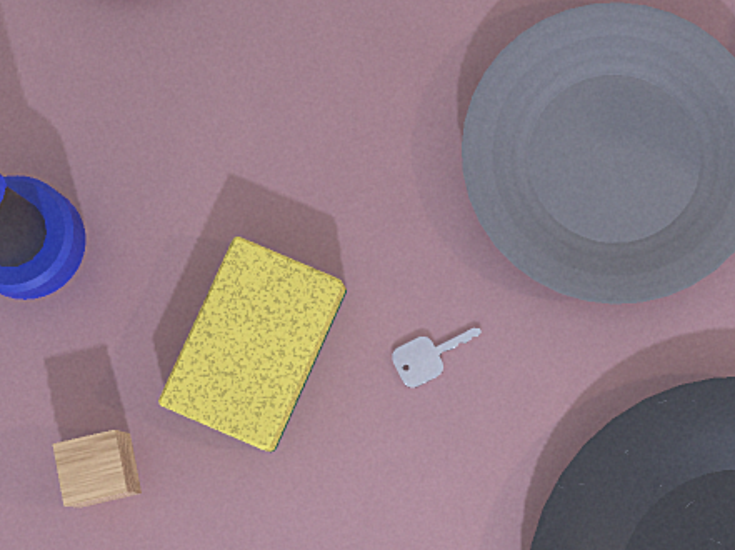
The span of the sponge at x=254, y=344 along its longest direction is 108 mm.
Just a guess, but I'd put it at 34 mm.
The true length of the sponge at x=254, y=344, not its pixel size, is 108 mm.
